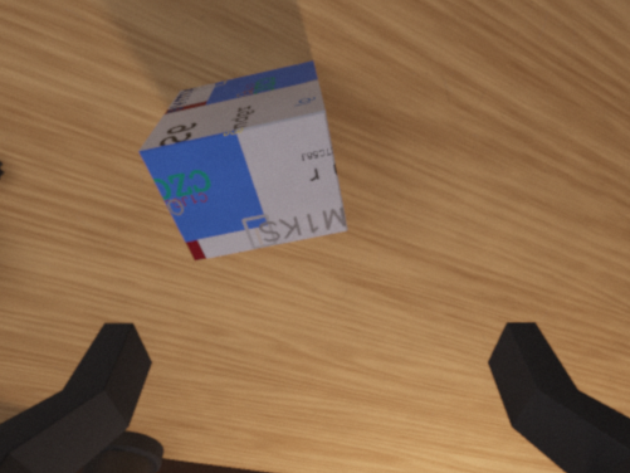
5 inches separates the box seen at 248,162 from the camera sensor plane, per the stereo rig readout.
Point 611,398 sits 14 inches from the camera.
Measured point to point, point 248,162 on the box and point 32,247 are 6 inches apart.
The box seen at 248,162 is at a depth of 5 inches.
